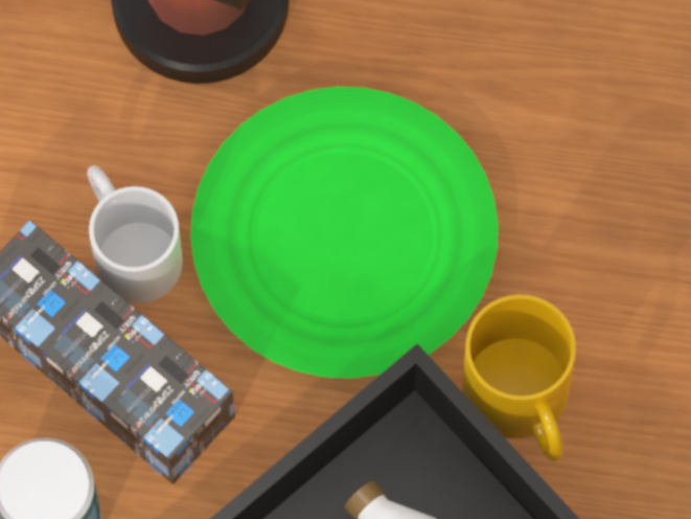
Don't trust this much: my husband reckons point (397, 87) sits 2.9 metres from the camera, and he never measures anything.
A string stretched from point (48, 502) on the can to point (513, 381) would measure 0.4 metres.
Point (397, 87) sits 3.3 metres from the camera.
